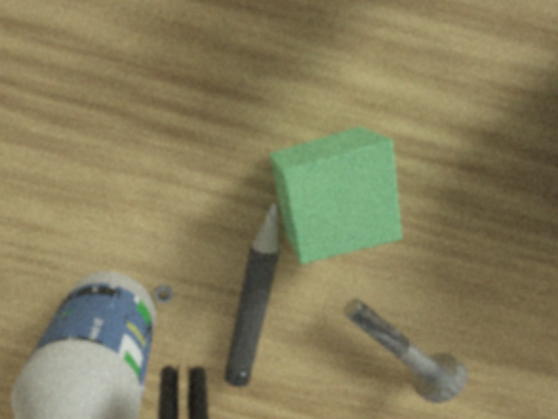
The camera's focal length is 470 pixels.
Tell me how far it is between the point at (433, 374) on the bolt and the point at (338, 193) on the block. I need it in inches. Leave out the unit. 5.1
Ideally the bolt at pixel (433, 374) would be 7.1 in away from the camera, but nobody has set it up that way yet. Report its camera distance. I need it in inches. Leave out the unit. 10.7
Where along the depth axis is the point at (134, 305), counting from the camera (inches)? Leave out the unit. 8.9
